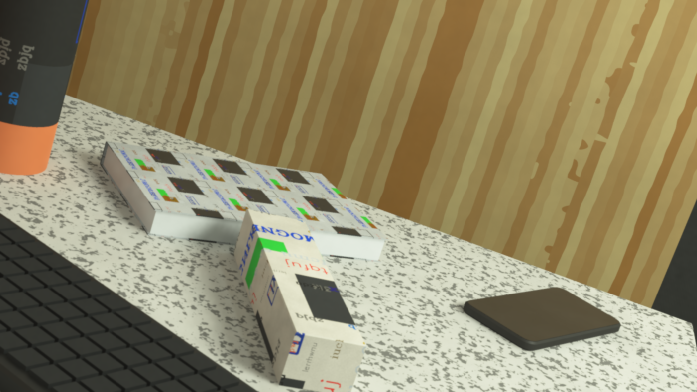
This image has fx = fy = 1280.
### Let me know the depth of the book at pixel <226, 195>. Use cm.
approximately 102.5 centimetres

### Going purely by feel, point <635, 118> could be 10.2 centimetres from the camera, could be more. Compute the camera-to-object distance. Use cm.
approximately 145.2 centimetres

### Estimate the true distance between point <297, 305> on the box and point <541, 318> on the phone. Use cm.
approximately 27.8 centimetres

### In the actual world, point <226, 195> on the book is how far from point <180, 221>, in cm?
approximately 7.1 centimetres

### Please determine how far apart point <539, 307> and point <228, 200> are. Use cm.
approximately 26.8 centimetres

